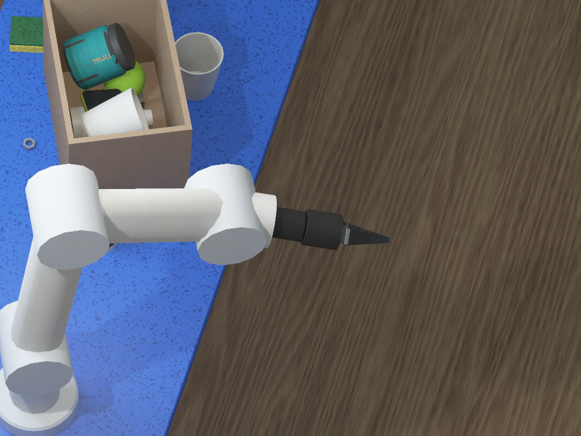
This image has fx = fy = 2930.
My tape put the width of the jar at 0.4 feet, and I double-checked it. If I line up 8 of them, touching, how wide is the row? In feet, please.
3.2 feet

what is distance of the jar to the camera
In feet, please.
about 17.4 feet

